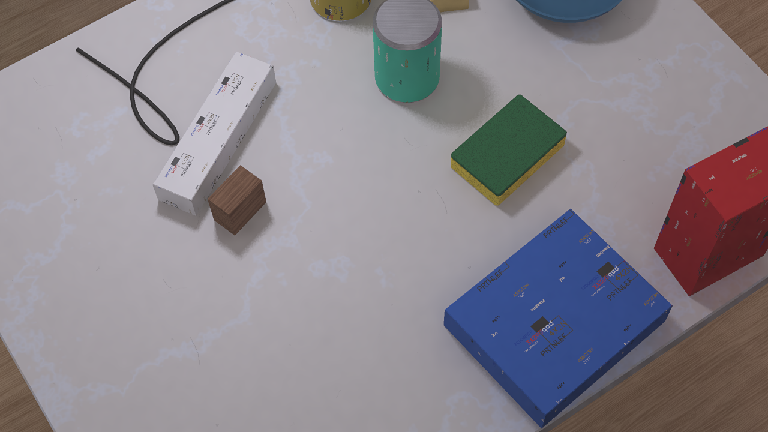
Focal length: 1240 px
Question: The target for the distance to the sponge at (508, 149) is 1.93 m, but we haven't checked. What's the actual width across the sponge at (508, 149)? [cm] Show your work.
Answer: Distance from the camera ≈ 134.7 cm
Edge pixels: (485, 123), (531, 174)
Size in the image = sqrt((531 - 485)^2 + (174 - 123)^2) = 69 px
Actual size = distance from the camera * size in the image / focal length = 134.7 * 69 / 1240 = 7.5 cm
